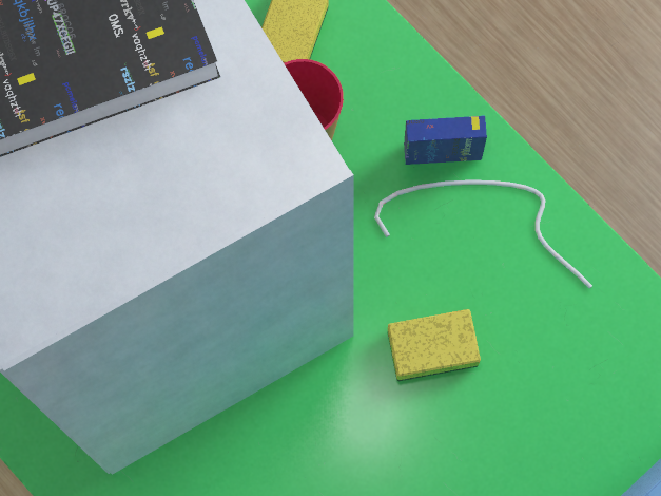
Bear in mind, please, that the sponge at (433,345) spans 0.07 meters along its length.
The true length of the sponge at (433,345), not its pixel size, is 0.07 meters.
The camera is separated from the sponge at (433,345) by 1.25 meters.
